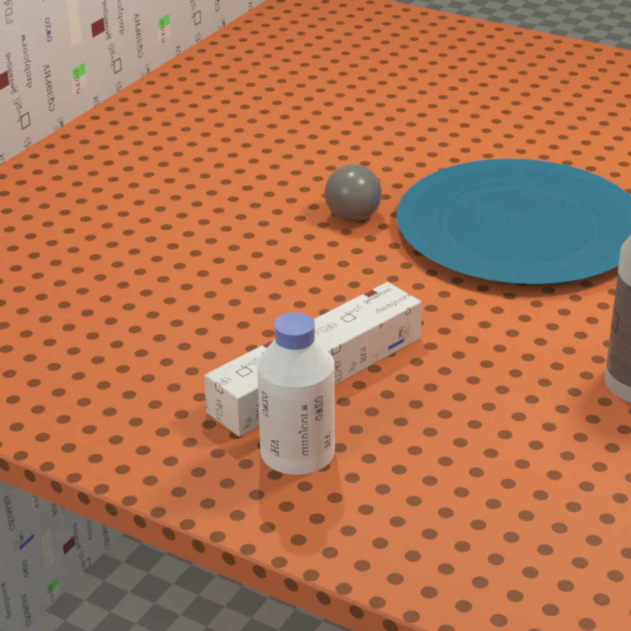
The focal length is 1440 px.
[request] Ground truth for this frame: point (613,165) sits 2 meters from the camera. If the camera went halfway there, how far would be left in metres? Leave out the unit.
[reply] 1
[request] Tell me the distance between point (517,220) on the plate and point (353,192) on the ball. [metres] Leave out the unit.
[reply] 0.22
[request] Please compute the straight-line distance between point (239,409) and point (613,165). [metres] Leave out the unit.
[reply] 0.773
